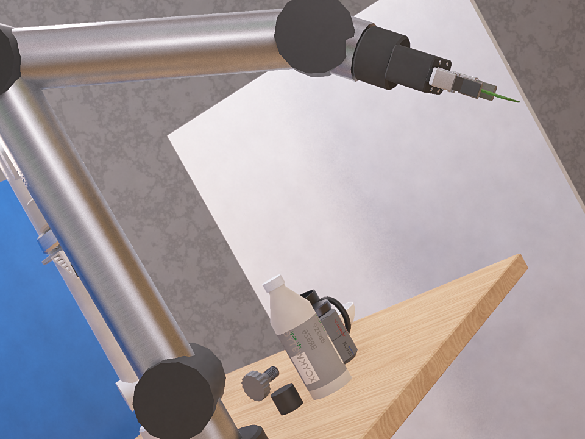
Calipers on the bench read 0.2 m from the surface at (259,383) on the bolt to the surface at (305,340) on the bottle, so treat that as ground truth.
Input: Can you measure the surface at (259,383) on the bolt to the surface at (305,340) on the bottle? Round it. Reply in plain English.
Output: 0.2 m
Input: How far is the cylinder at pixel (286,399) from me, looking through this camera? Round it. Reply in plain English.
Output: It's 1.3 m away.
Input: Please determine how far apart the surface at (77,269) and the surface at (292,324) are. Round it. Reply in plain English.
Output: Straight line: 0.3 m.
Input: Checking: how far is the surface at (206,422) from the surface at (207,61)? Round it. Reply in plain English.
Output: I get 0.4 m.
